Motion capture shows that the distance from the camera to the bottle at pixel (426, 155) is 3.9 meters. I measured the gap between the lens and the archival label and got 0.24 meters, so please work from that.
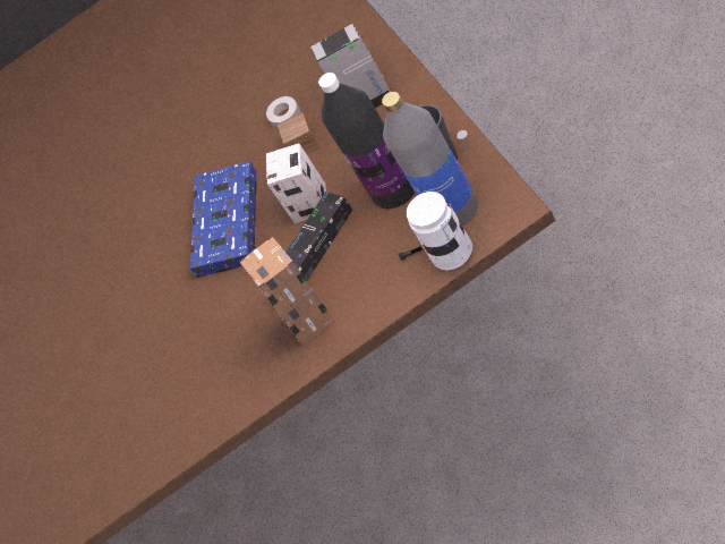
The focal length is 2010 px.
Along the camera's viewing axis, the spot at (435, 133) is 3.9 meters out.
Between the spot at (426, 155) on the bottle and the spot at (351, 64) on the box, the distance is 0.4 meters.
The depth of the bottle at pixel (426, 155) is 3.9 meters.
